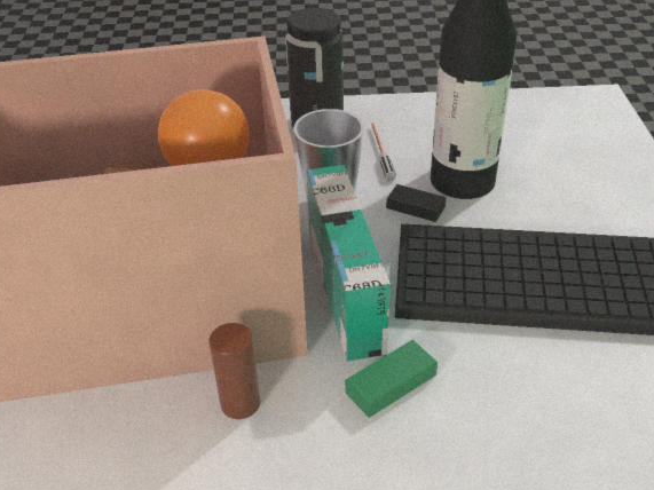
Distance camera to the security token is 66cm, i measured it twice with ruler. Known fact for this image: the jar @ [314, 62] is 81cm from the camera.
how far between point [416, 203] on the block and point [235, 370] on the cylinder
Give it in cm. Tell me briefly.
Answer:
28.8 centimeters
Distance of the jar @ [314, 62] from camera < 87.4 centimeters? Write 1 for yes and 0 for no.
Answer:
1
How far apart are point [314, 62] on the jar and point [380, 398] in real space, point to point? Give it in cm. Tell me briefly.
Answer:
38.1 centimeters
